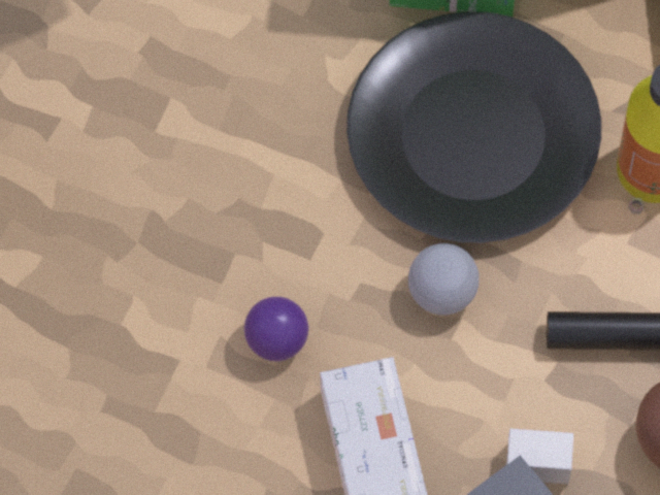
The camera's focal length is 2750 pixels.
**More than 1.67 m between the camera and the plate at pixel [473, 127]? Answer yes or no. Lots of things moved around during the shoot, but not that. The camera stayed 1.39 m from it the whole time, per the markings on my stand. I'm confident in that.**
No

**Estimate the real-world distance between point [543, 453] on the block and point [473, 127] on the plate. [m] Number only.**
0.18

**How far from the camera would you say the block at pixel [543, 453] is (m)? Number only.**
1.3

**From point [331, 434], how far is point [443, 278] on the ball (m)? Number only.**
0.09

